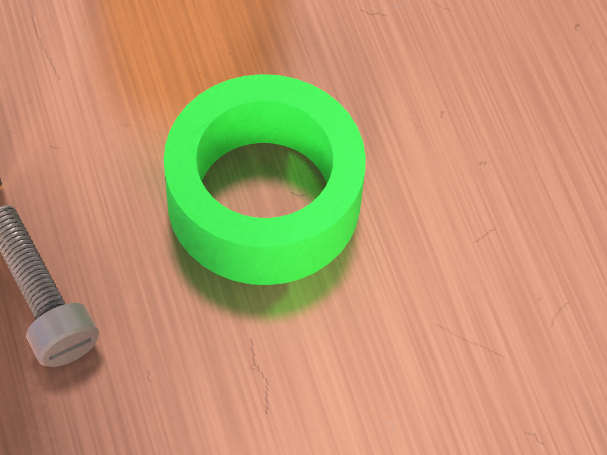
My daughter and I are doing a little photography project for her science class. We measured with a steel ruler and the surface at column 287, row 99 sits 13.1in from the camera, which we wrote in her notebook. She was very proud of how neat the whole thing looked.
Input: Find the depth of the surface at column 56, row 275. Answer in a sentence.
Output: Relative to the camera, the surface at column 56, row 275 sits at a depth of 13in.
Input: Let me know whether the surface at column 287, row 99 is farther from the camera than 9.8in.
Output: Yes
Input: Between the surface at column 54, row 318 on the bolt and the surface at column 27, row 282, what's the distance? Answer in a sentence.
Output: The vector from the surface at column 54, row 318 on the bolt to the surface at column 27, row 282 has a length of 0.5in.
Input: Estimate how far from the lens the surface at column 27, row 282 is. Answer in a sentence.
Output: In camera coordinates, the surface at column 27, row 282 has a depth of 12.5in.
